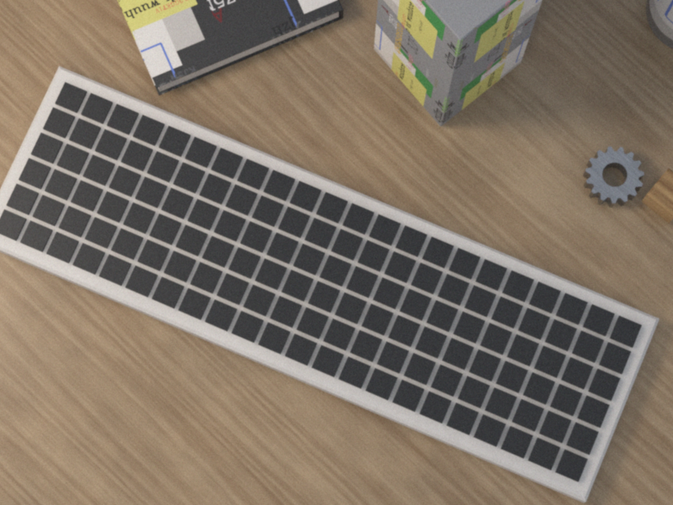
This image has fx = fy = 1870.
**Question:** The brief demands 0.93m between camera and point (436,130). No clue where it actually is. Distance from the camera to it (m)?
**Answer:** Roughly 1.26m.

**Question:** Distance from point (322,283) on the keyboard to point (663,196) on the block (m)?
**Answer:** 0.23m or so.

